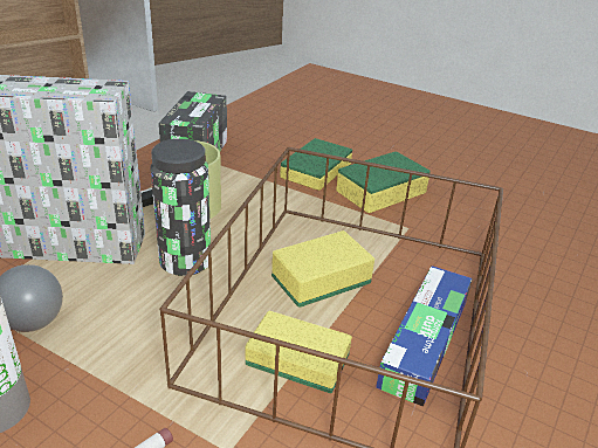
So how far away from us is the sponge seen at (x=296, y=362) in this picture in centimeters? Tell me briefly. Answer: About 55 cm from the camera.
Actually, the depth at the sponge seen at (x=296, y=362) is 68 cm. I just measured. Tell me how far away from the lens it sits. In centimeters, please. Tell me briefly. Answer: That's 68 cm.
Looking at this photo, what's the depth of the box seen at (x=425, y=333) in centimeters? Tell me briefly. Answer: That's 71.2 cm.
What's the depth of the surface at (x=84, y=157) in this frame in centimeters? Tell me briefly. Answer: The camera is 76.8 cm from the surface at (x=84, y=157).
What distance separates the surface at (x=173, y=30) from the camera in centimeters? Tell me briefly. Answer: 495.1 cm from the camera.
